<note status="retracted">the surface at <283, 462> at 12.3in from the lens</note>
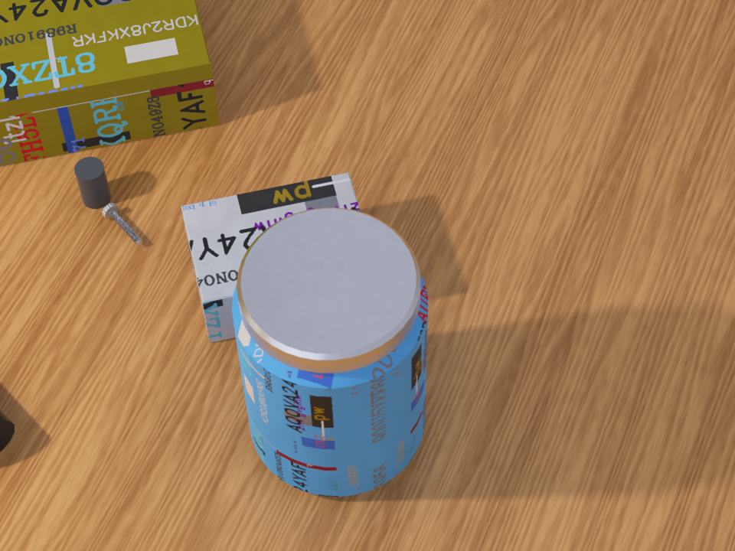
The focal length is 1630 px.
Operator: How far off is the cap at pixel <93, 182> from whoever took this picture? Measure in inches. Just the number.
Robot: 35.2
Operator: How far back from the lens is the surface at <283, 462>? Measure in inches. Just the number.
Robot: 31.2
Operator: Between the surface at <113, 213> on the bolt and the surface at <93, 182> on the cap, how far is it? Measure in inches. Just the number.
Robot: 0.9
